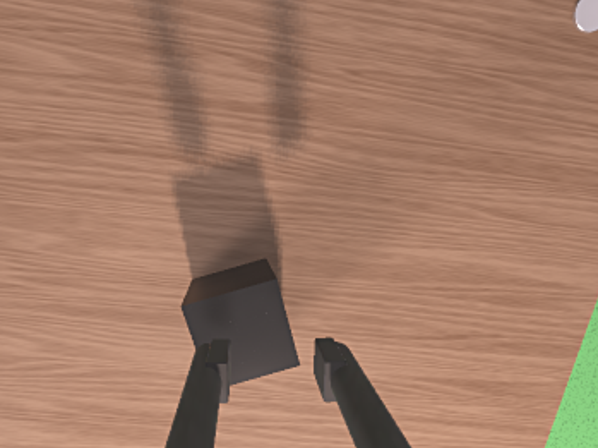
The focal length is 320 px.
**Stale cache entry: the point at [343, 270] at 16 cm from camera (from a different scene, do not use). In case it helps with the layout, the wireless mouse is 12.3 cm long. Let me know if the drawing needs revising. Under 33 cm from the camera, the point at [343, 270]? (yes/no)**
Yes

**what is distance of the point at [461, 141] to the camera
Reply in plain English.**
Maybe 21.4 cm.

